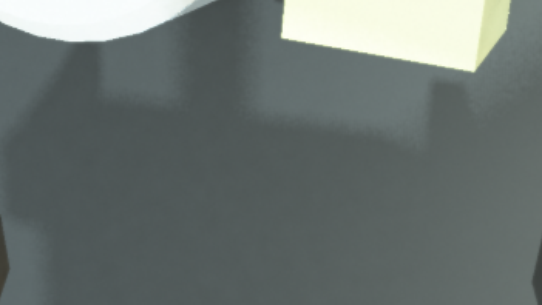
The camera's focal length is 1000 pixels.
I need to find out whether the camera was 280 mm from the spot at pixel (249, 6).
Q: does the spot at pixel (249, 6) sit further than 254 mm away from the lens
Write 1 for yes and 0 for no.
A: 0
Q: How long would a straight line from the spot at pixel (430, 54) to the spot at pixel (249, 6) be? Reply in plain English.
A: Estimated: 57 mm.
